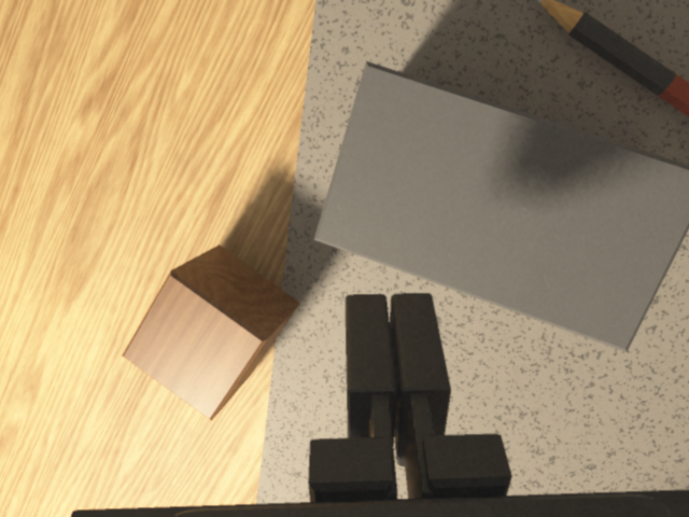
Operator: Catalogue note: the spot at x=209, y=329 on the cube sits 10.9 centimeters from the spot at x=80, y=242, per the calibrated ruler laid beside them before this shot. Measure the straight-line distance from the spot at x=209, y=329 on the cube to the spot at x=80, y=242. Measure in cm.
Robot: 10.9 centimeters
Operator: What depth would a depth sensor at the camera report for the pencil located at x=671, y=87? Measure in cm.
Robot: 21.3 centimeters
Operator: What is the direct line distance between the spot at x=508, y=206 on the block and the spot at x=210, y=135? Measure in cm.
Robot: 15.4 centimeters
